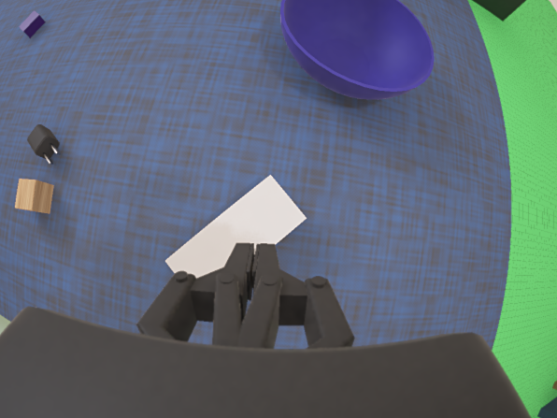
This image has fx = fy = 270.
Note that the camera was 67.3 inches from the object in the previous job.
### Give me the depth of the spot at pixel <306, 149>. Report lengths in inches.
9.4

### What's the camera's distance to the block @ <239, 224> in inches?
7.6

